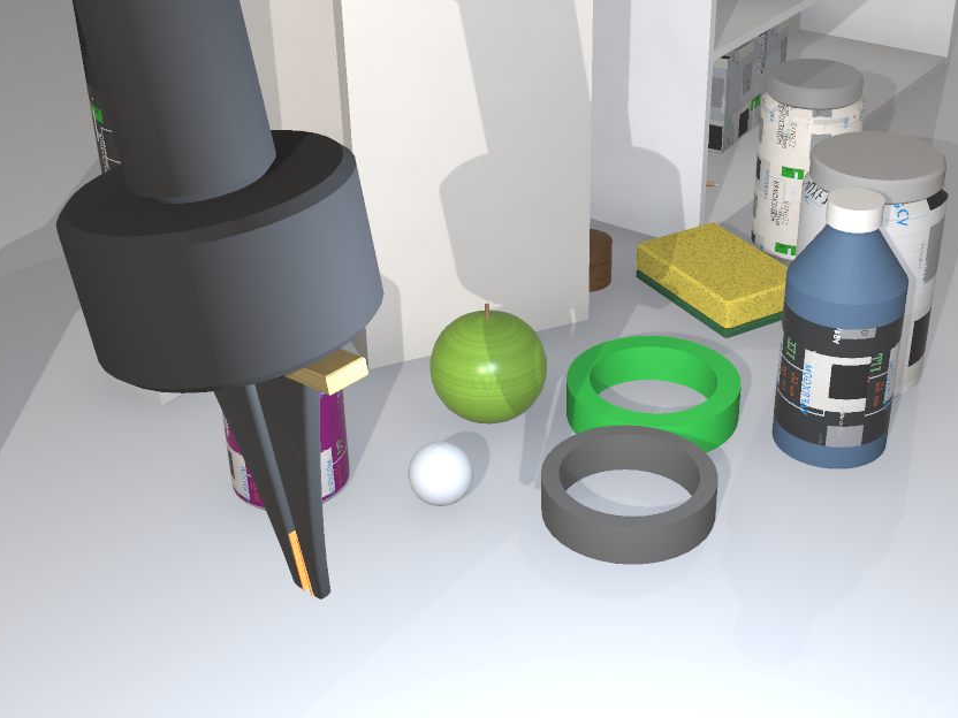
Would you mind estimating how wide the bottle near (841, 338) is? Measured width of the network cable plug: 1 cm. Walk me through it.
Distance ≈ 79.9 cm
Endpoints: (782, 321), (900, 334)
Apparent size = √((900 - 782)² + (334 - 321)²) = 119 px
Focal length ≈ 1460 px
True size = distance × apparent size / focal length = 79.9 × 119 / 1460 = 6.5 cm
